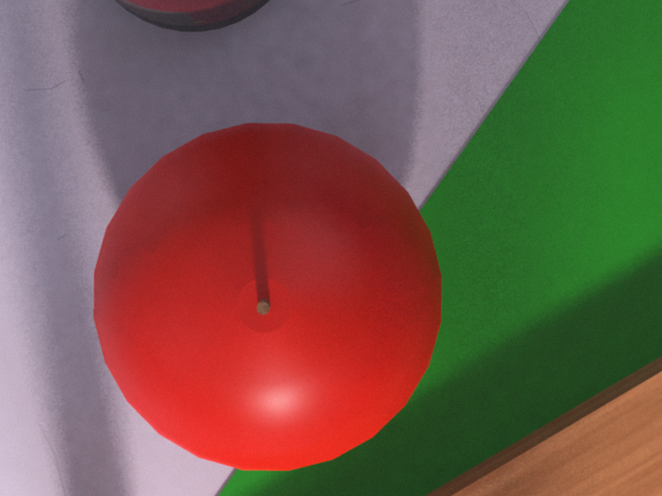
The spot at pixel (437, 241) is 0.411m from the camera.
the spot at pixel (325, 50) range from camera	0.41m
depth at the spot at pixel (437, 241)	0.411m
